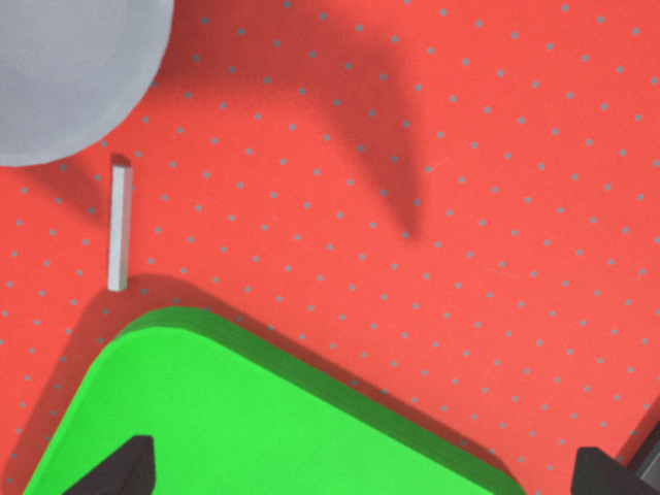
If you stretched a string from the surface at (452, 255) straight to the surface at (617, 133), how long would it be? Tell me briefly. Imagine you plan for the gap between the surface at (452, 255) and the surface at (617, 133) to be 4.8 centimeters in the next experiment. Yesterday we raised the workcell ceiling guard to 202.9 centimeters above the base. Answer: Measured in 3D, the distance from the surface at (452, 255) to the surface at (617, 133) is 6.1 centimeters.
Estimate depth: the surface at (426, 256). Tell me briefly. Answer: The distance between the lens and the surface at (426, 256) is 17.3 centimeters.
